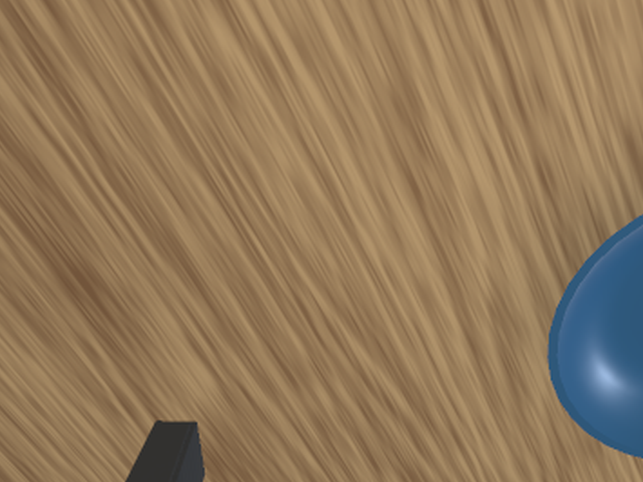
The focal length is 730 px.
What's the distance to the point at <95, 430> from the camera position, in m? approximately 0.276 metres
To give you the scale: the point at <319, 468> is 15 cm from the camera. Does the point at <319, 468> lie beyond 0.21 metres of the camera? no
